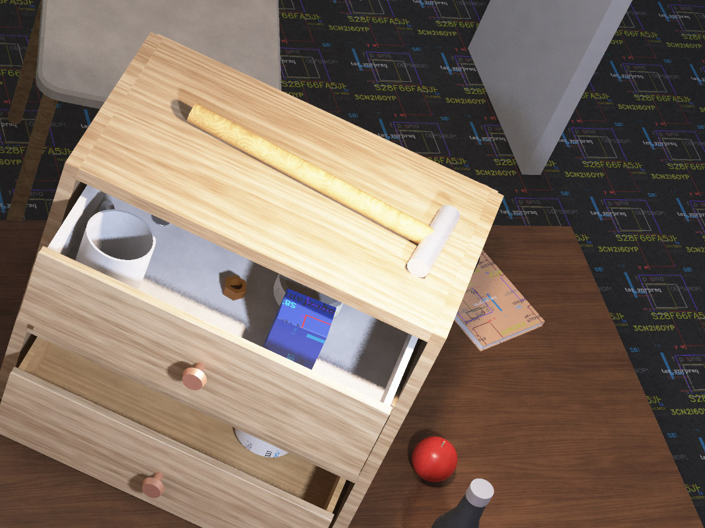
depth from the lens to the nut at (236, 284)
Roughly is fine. 2.7 metres.
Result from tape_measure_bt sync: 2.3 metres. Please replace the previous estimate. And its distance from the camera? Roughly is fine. 2.3 metres.
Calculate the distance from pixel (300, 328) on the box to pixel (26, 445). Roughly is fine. 0.4 metres.
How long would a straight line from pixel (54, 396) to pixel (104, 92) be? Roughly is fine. 1.1 metres.
